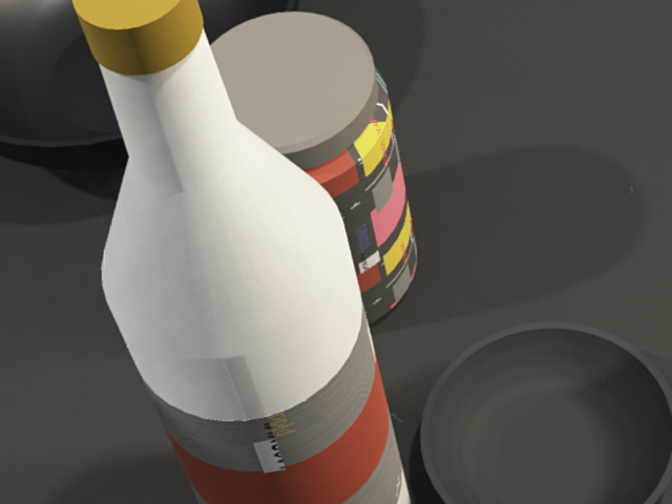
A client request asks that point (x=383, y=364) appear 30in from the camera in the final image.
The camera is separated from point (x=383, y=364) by 27.5in.
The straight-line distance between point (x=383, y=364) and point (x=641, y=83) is 7.3in.
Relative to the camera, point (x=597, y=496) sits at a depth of 25.4in.
